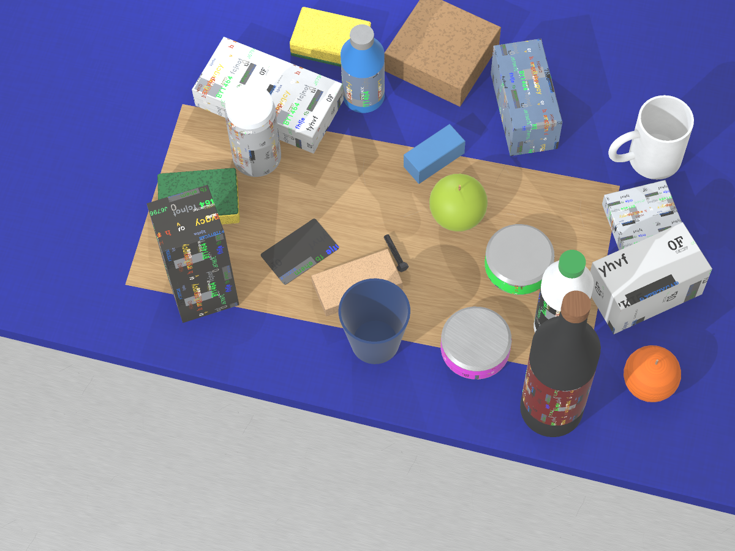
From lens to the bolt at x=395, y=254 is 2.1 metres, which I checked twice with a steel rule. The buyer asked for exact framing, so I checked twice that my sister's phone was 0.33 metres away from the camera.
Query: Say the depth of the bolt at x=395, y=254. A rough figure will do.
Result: 2.1 metres
